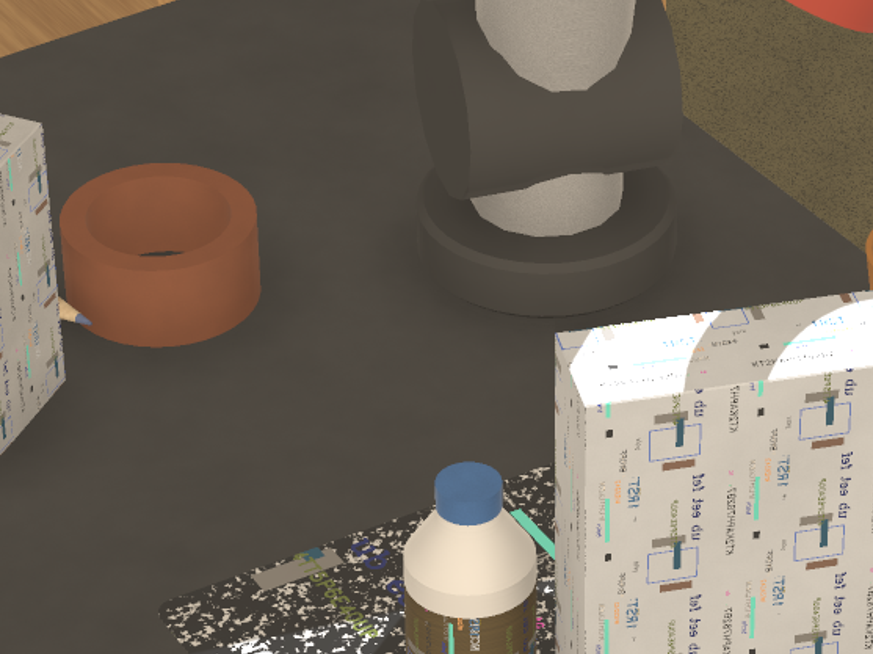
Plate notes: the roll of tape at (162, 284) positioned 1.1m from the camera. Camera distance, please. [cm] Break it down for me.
Depth: about 110.0 cm (given)
Answer: 110.0 cm
